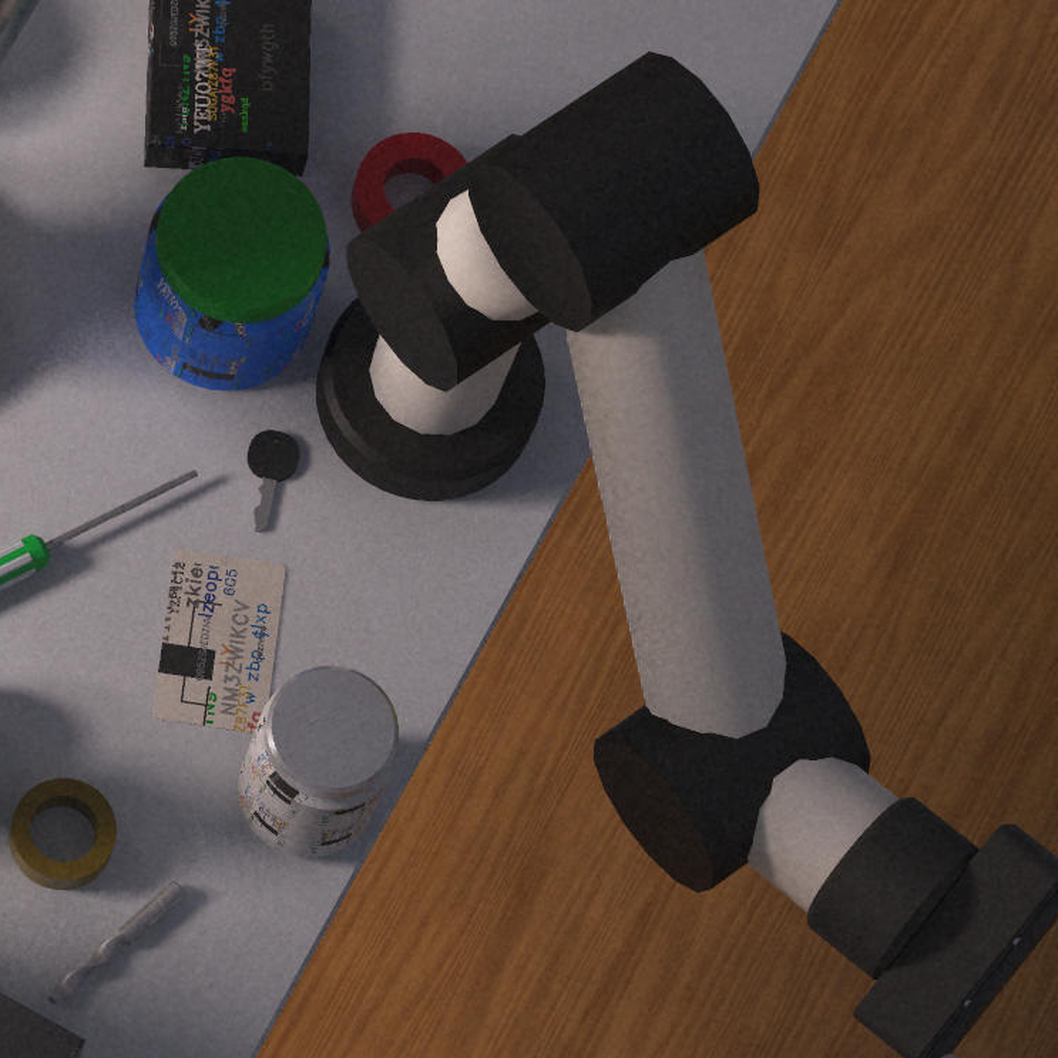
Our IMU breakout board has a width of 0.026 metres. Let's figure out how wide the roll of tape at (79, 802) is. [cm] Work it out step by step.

Distance ≈ 226.5 cm
Edge pixels: (10, 833), (116, 833)
Apparent size = 116 - 10 = 106 px
Focal length ≈ 4860 px
Real size = distance · apparent size / focal length = 226.5 · 106 / 4860 = 4.9 cm
